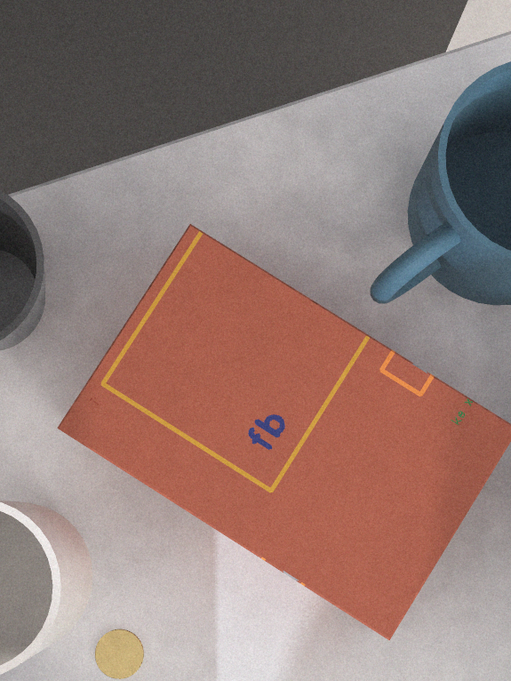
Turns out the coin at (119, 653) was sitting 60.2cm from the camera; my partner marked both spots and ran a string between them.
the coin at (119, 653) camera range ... 60.2cm
